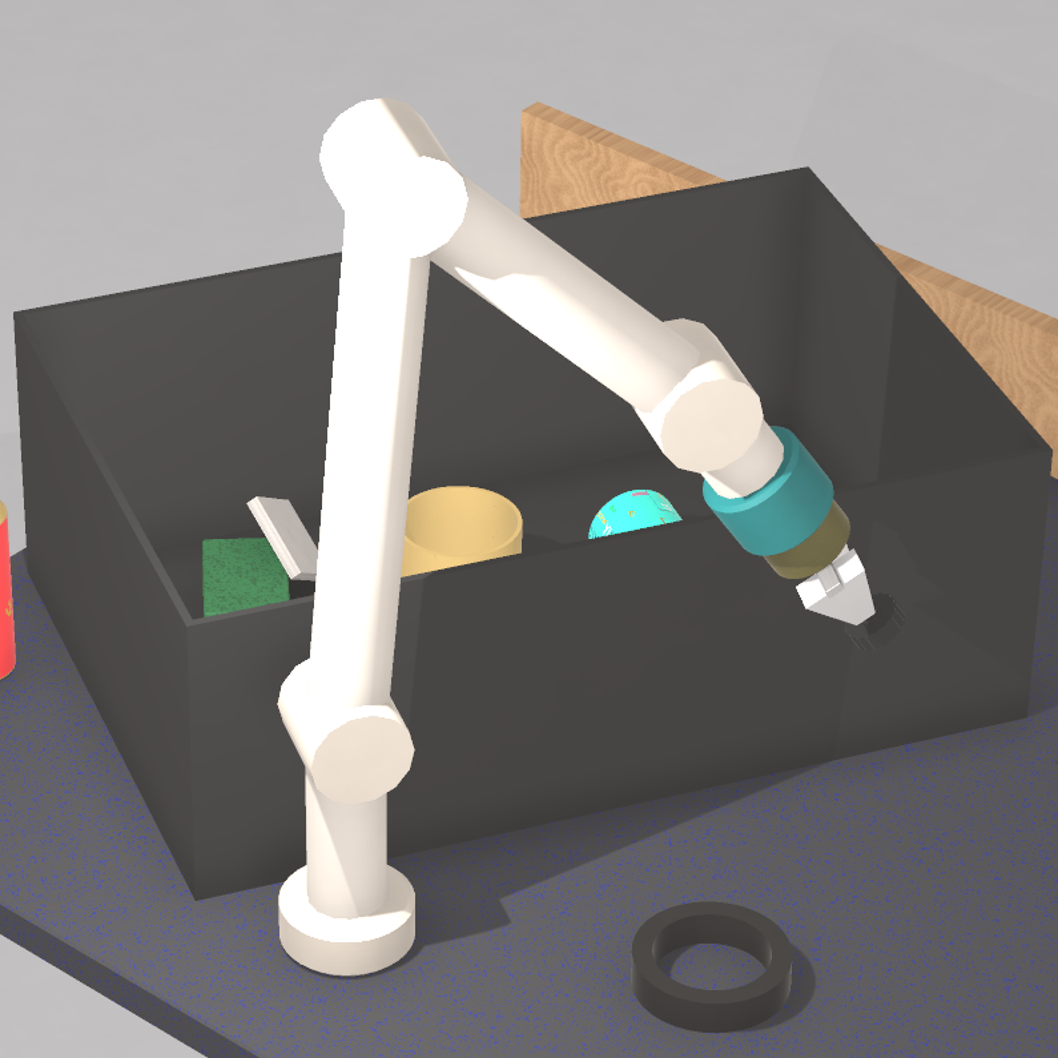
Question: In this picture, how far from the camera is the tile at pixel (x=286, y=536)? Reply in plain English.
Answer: Estimated at 10.8 ft.

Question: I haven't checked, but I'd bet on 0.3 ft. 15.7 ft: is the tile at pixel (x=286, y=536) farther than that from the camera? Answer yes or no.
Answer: No

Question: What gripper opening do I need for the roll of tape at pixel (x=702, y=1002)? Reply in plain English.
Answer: I'd put it at 0.3 ft.

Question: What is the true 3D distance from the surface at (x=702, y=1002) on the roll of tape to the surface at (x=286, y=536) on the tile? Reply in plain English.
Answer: approx 1.8 ft

